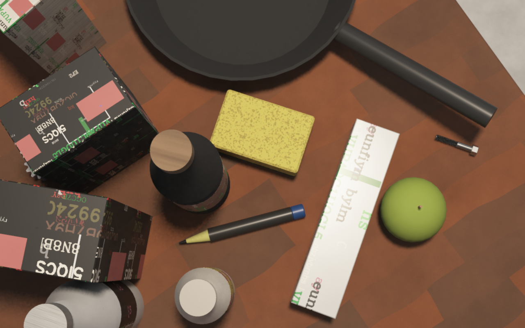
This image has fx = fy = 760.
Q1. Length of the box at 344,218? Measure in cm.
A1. 18.7 centimeters

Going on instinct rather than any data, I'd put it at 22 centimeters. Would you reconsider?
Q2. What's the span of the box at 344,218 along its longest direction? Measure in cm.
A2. 18.7 centimeters

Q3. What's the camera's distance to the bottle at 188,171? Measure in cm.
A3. 56.9 centimeters

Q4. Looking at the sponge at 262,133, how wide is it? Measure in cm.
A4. 6.1 centimeters

